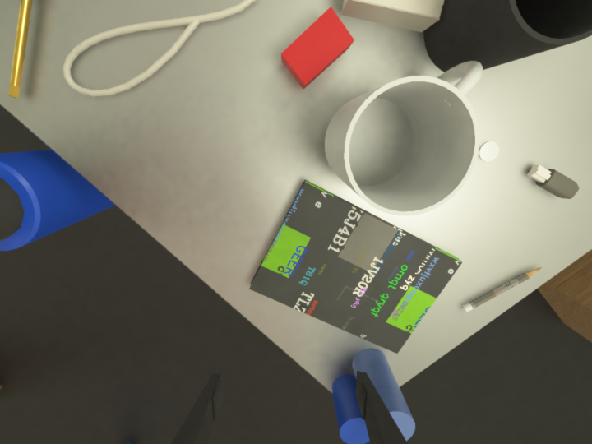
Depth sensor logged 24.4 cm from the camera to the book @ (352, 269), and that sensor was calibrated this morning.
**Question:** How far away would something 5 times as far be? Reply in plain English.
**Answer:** It works out to 122 cm.

